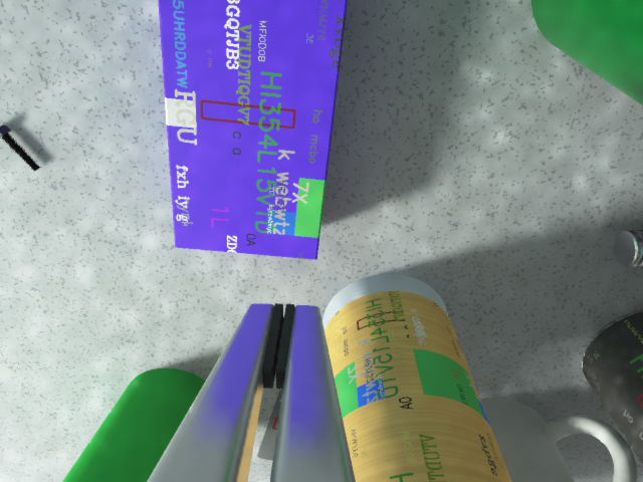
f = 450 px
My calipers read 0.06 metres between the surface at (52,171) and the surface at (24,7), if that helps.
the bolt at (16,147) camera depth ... 0.18 metres
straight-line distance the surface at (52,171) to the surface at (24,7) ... 0.06 metres
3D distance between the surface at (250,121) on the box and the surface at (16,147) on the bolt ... 0.1 metres
